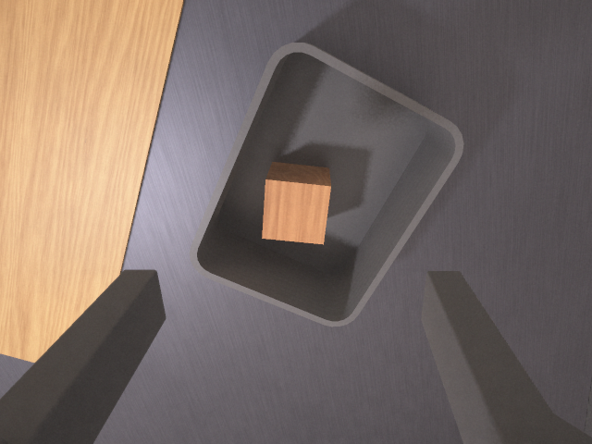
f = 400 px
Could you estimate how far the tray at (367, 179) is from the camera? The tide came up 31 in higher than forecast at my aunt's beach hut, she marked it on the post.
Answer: 8.8 in
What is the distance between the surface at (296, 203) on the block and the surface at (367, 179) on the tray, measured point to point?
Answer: 2 in
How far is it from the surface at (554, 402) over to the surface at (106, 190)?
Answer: 13.4 in
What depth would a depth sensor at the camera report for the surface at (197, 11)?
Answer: 7.8 in
